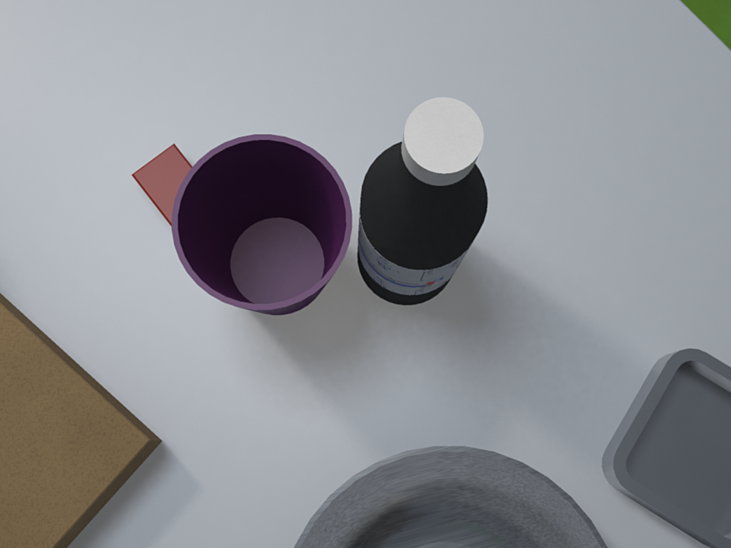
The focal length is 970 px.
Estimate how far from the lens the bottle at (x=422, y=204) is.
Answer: 40.9 cm
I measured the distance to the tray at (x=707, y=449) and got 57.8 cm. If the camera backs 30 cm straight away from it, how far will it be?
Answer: 87.8 cm
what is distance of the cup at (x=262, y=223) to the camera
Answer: 59.6 cm
